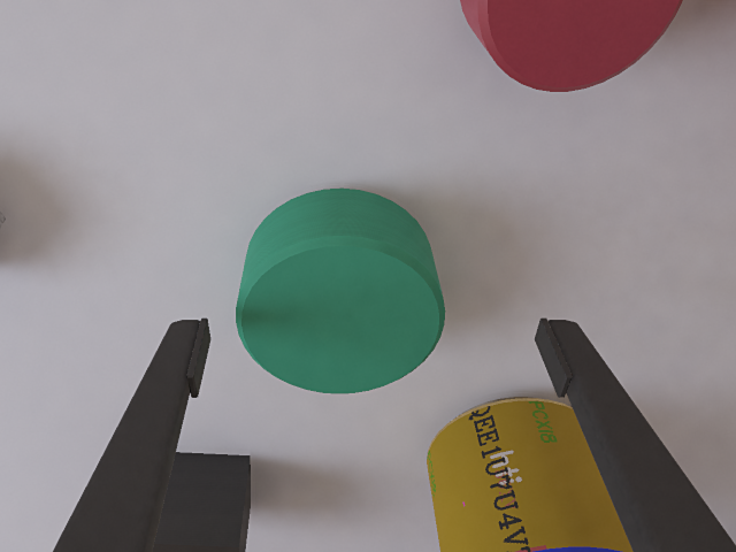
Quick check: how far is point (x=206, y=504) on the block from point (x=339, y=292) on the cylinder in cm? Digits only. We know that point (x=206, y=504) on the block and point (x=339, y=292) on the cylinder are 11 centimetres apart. 11
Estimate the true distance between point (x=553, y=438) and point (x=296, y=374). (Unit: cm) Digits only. 9
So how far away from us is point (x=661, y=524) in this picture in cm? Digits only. 10
